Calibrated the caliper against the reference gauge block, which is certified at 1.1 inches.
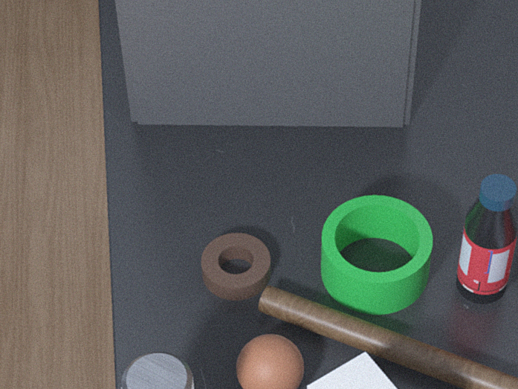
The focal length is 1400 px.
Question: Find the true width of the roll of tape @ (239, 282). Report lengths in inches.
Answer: 2.4 inches

